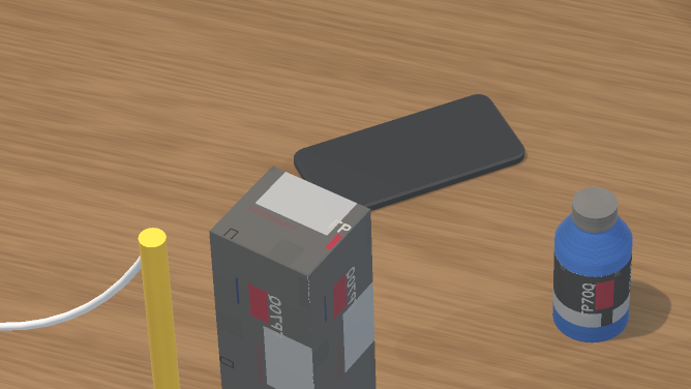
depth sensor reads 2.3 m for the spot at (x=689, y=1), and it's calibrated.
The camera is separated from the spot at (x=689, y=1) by 2.3 m.
